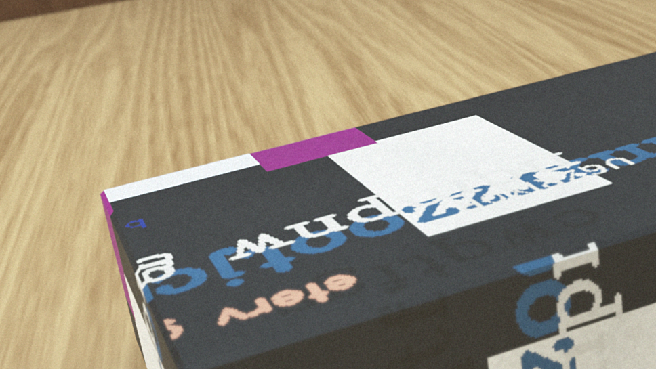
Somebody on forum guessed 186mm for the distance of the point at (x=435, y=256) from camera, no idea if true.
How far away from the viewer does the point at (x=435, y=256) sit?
145mm
